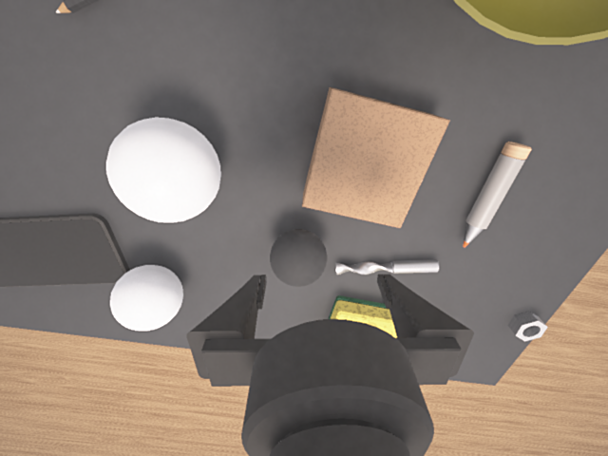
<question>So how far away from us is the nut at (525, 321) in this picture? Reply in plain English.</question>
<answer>It's roughly 280 millimetres from the lens.</answer>
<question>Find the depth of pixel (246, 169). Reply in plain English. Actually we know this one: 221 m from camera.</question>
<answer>Roughly 221 millimetres. The 221 m figure must have the wrong number or unit.</answer>
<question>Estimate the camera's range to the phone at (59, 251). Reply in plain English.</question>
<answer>The depth is 254 millimetres.</answer>
